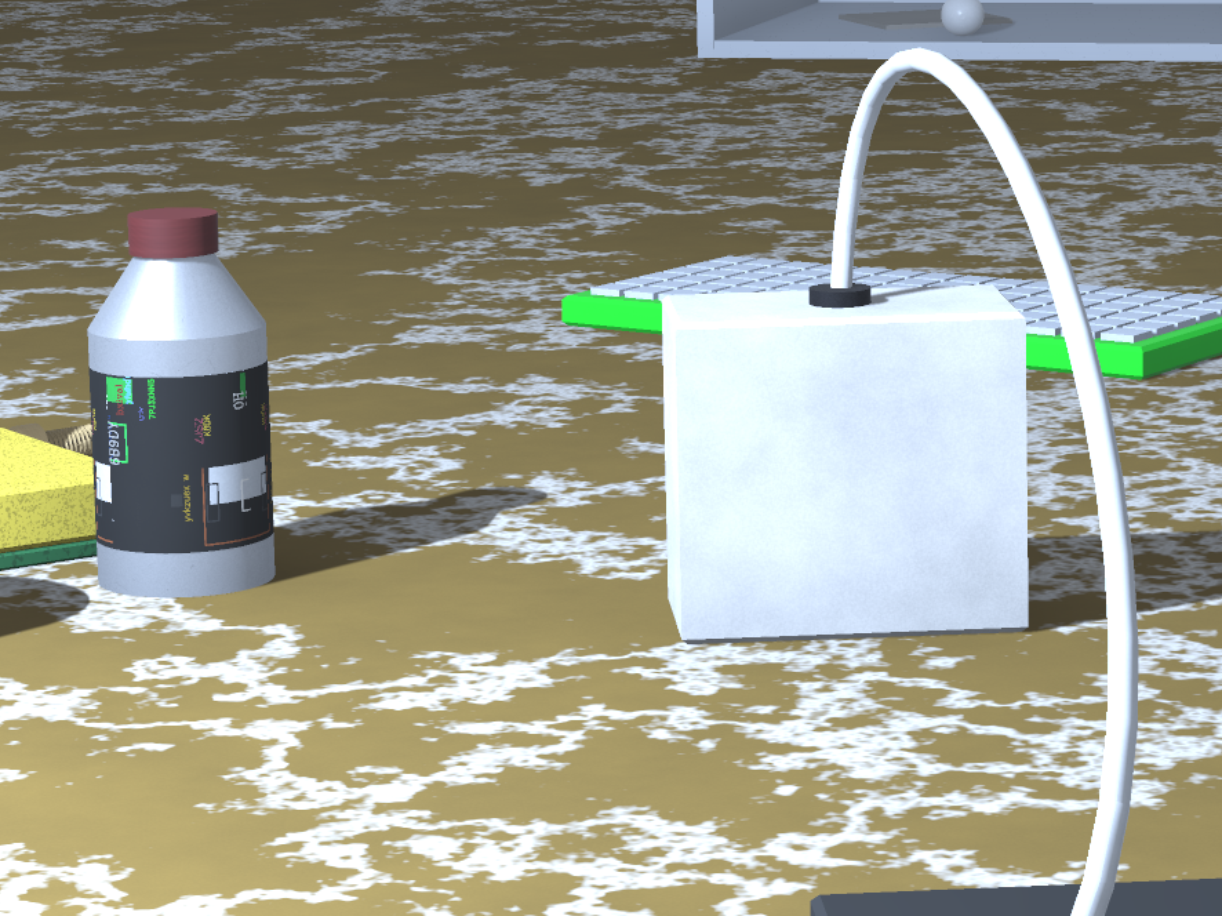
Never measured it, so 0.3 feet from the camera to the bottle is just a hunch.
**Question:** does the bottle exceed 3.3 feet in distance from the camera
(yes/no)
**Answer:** Yes.

